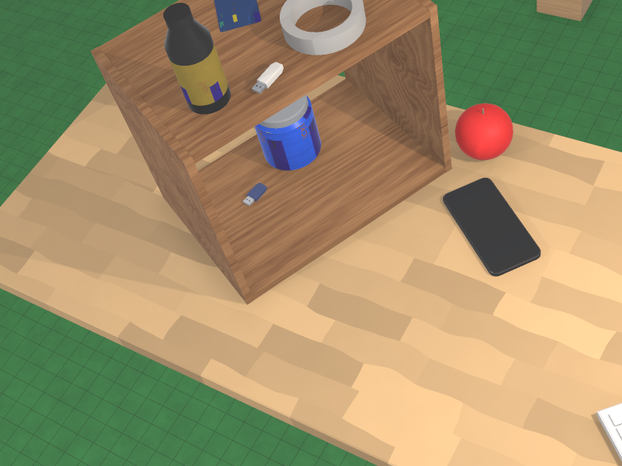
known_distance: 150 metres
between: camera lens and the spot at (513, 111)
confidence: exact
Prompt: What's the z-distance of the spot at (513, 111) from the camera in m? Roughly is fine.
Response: That 150 metres doesn't fit this picture. I'd estimate 2.59 metres.

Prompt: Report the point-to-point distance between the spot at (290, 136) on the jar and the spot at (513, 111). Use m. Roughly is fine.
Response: ~1.39 metres.

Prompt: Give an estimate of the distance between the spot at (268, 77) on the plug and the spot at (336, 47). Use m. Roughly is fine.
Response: ~0.09 metres.

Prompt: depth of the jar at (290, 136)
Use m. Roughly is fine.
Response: ~1.35 metres.

